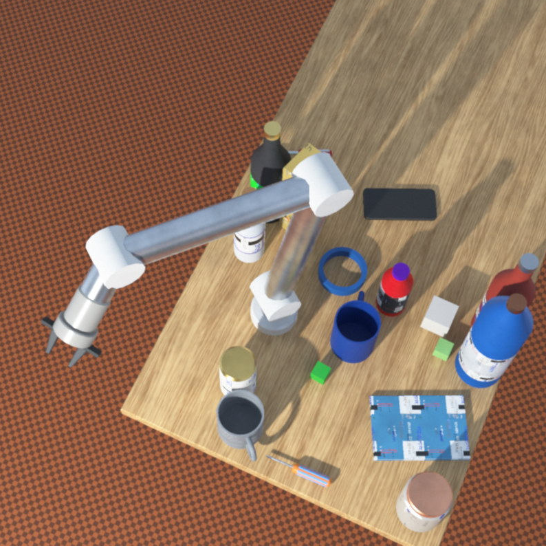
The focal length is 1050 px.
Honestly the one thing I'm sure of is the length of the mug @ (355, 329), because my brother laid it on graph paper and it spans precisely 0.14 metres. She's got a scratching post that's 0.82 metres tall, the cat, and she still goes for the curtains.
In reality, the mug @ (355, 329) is 0.09 metres wide.
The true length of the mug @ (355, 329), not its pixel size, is 0.14 metres.
